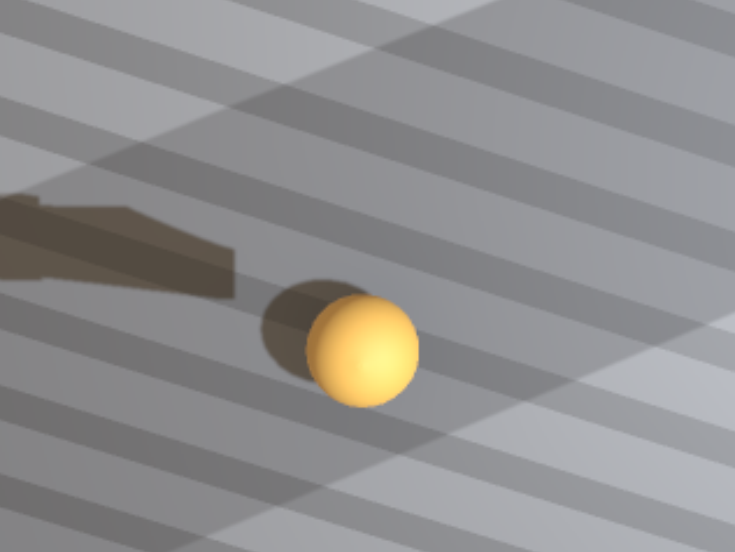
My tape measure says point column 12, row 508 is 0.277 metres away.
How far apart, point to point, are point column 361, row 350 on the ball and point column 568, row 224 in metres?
Around 0.062 metres
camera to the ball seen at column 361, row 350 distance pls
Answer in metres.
Around 0.237 metres
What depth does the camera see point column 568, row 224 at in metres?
Around 0.257 metres
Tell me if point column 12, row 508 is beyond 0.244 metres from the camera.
Yes
